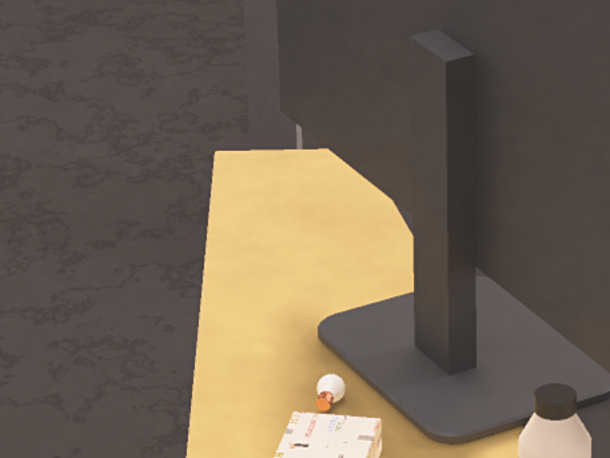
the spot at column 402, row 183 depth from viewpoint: 256 cm
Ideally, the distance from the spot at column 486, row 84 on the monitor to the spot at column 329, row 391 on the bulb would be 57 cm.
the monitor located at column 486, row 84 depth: 239 cm
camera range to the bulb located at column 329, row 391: 248 cm
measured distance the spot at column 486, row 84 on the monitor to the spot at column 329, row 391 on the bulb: 28 cm
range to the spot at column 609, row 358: 232 cm
